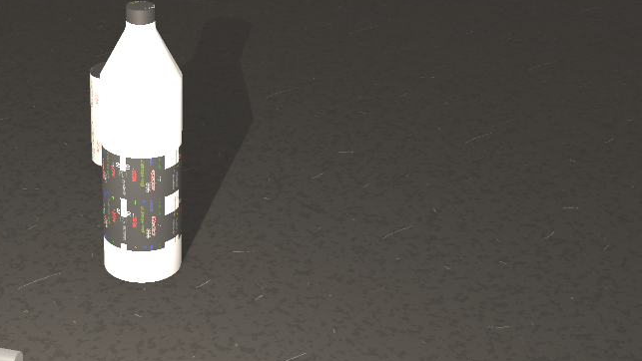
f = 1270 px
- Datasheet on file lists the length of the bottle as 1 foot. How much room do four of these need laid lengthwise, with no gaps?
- 4 feet.
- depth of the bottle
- Approximately 4.3 feet.
